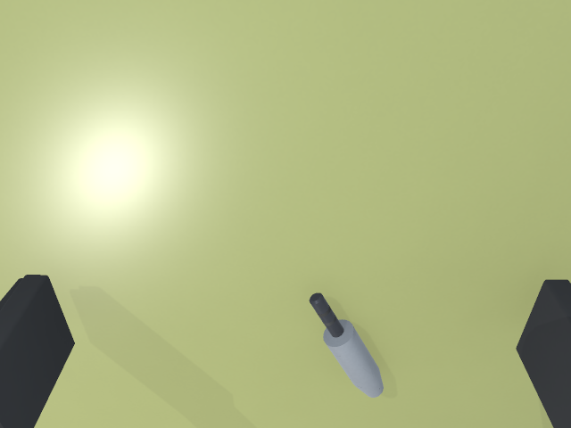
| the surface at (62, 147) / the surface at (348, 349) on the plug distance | 8 centimeters |
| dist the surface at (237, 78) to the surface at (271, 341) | 7 centimeters |
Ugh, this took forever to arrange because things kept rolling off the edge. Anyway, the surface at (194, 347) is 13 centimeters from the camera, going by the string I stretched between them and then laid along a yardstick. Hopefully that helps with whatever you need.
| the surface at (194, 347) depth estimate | 13 centimeters |
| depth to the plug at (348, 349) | 12 centimeters |
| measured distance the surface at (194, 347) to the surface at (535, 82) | 10 centimeters |
